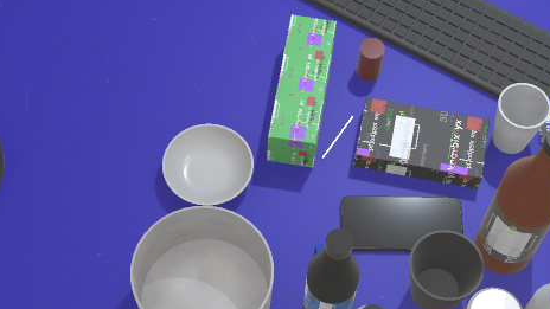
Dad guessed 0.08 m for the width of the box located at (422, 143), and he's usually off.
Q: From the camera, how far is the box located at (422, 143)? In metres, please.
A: 1.48
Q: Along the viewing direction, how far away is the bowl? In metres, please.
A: 1.49
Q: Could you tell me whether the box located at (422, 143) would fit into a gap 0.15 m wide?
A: Yes
